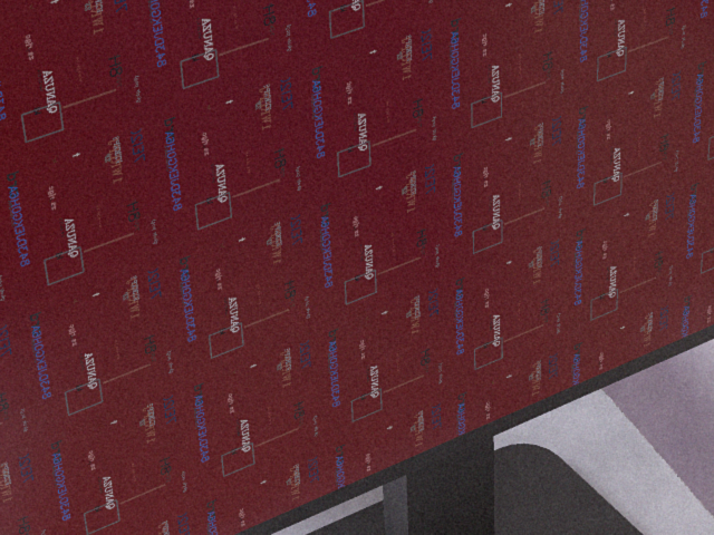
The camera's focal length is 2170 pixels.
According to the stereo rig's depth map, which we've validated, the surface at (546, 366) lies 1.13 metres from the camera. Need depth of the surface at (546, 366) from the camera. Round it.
1.13 metres
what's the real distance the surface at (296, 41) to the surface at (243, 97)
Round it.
0.03 metres
